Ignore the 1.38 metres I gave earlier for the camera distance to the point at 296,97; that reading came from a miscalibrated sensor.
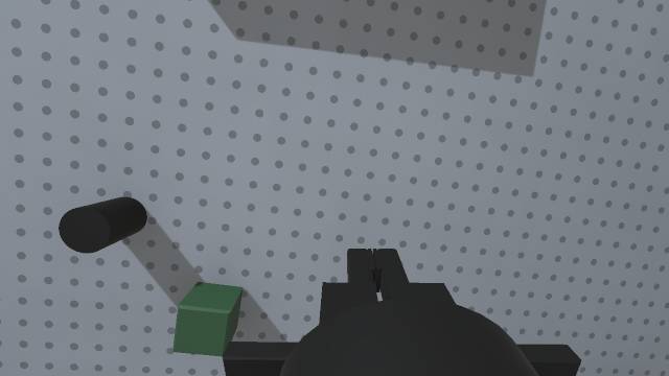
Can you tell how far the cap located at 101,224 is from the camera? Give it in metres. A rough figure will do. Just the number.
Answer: 0.12
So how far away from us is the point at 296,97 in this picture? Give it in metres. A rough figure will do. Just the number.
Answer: 0.15
